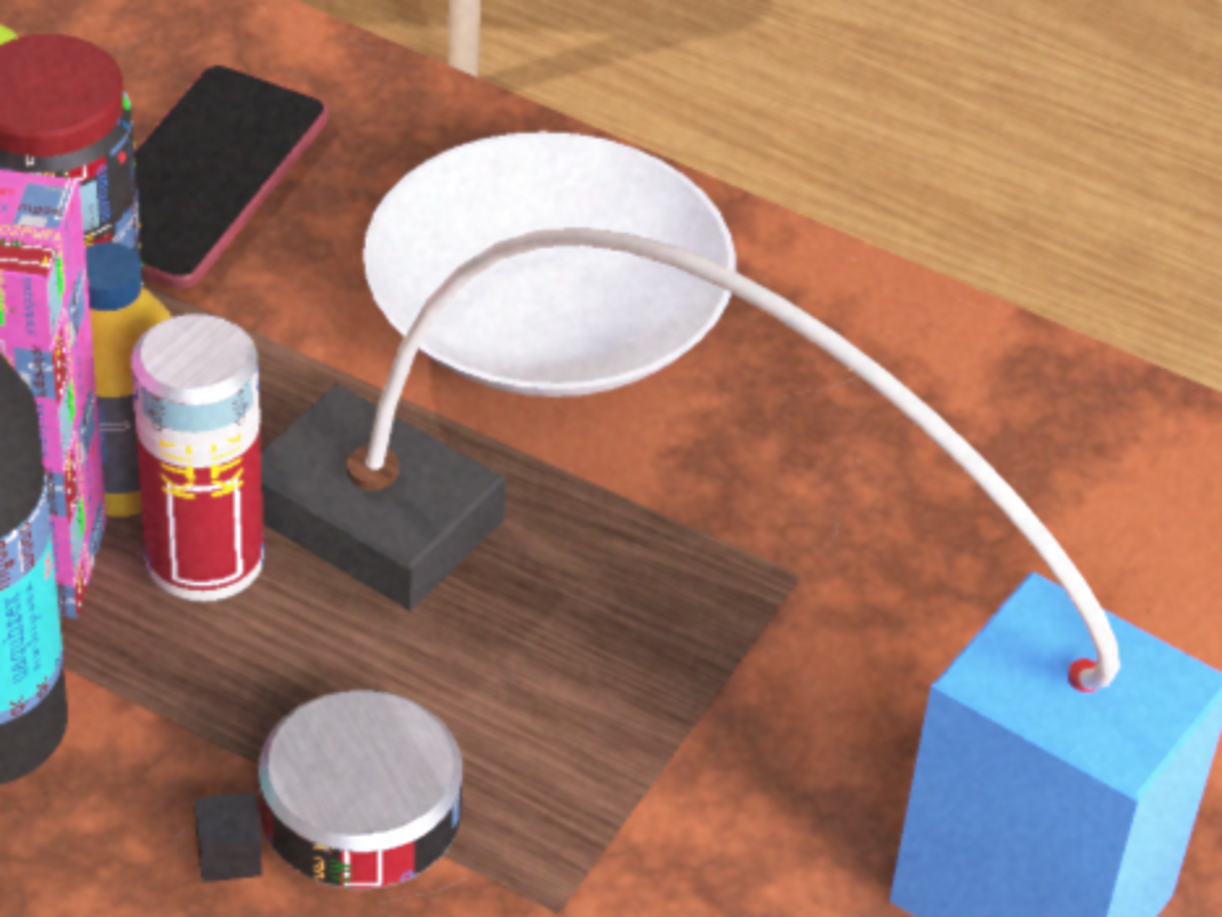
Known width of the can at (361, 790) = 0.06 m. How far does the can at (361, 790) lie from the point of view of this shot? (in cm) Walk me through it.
Physical size = 6.0 cm (given)
Edge pixels: (259, 788), (460, 788)
Apparent size = 460 - 259 = 201 px
Focal length ~ 3460 px
Depth = focal length * physical size / apparent size = 3460 * 6.0 / 201 = 103.3 cm
